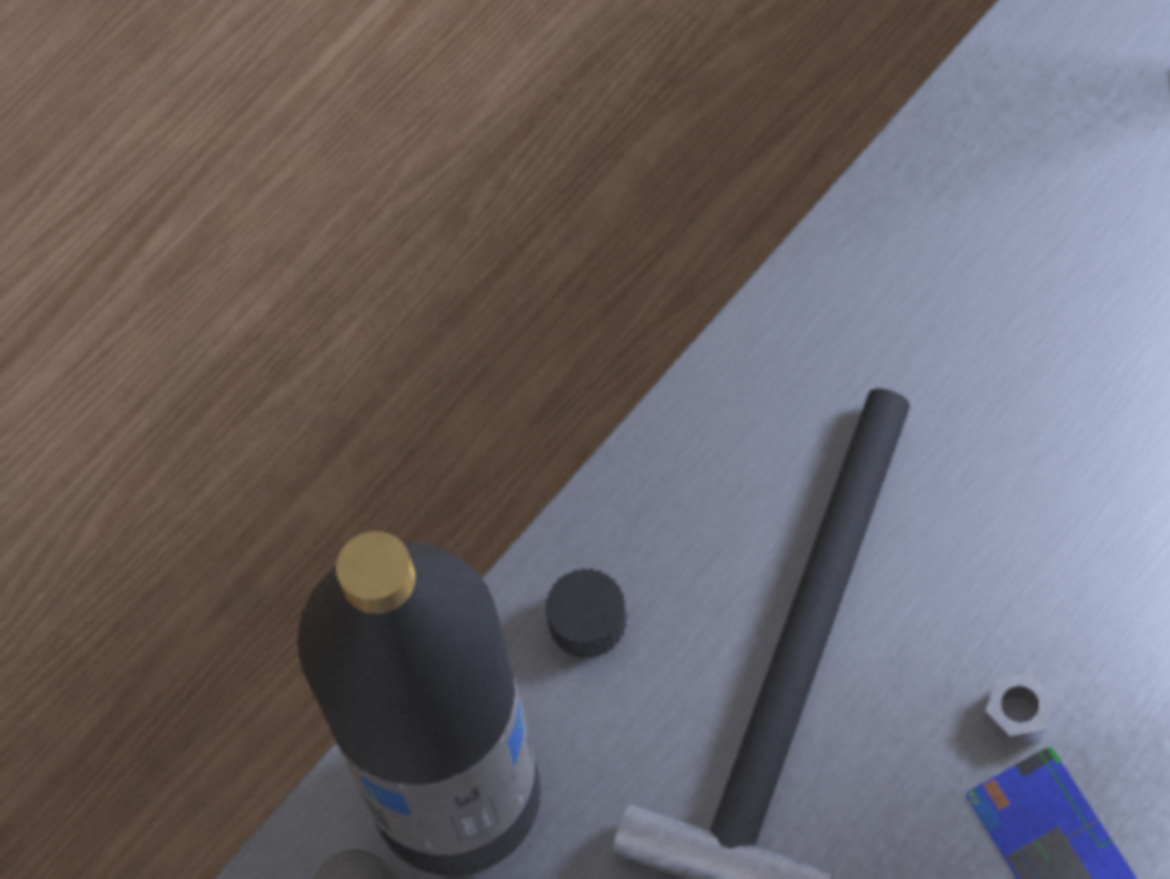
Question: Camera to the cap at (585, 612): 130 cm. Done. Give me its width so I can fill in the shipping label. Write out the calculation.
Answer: Distance = 130.0 cm (your figure)
Edges: (547, 621), (624, 605)
Size in pixels = sqrt((624 - 547)^2 + (621 - 605)^2) = 79 px
Focal length ≈ 2470 px
Physical size = distance * size in pixels / focal length = 130.0 * 79 / 2470 = 4.2 cm
